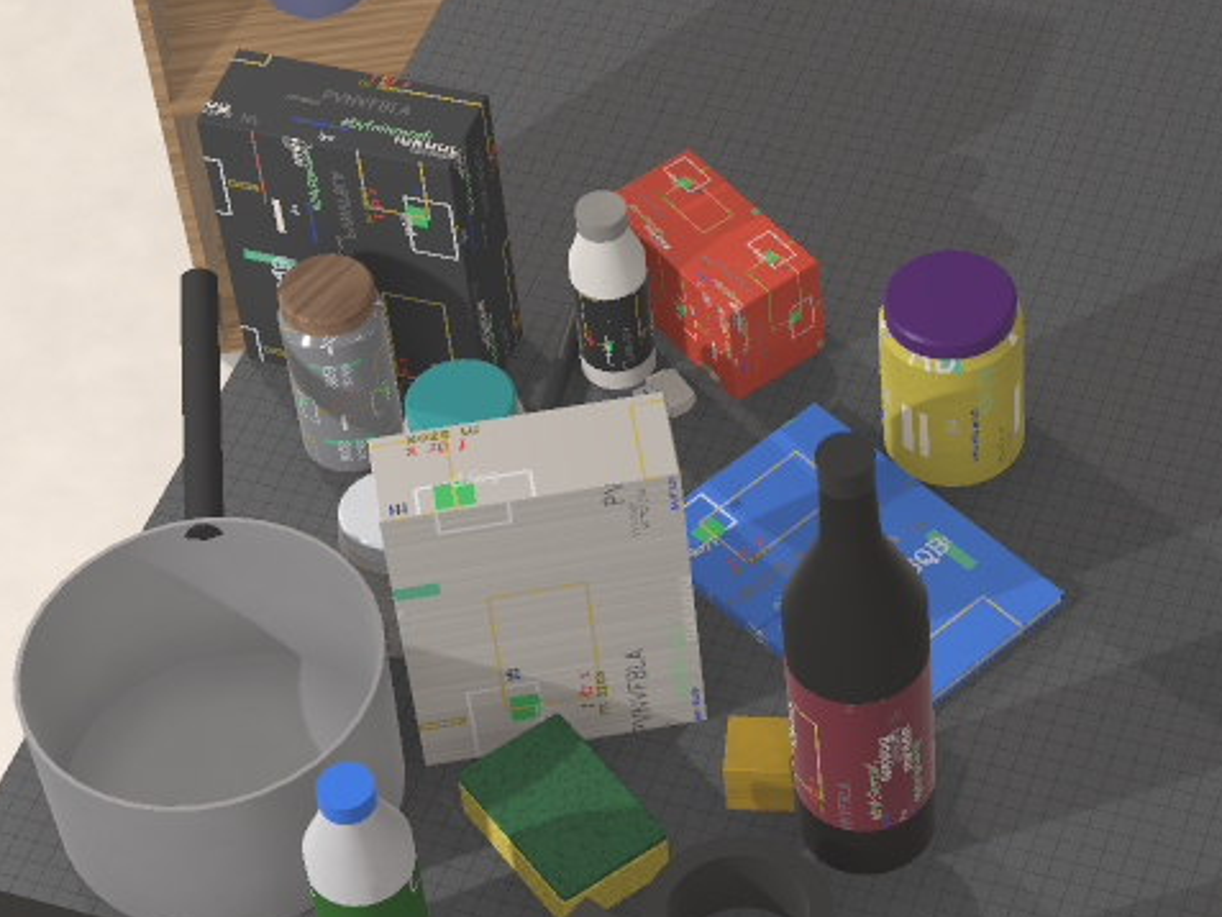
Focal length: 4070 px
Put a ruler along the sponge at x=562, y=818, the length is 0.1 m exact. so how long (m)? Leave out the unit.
0.1
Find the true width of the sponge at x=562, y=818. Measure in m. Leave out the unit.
0.07
